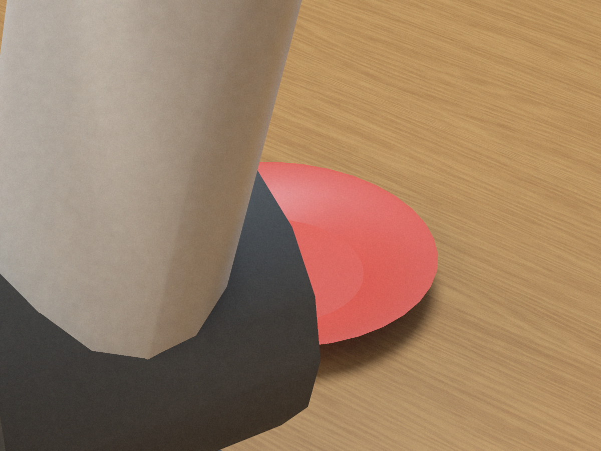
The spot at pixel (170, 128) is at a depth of 53.6 cm.
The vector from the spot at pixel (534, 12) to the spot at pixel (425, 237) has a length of 26 cm.
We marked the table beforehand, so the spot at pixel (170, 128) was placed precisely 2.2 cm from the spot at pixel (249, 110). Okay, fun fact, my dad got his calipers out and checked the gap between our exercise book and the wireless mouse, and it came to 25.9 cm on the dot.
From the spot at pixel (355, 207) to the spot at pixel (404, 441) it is 13.9 cm.
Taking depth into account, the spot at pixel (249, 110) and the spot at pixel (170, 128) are 2.2 cm apart.
